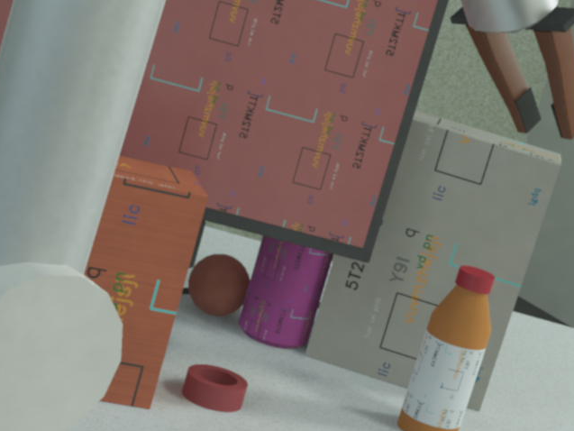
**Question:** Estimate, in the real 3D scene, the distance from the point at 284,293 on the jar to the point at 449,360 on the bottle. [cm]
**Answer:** 18.9 cm

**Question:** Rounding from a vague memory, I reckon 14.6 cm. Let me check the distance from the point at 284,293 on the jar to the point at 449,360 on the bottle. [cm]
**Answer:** 18.9 cm

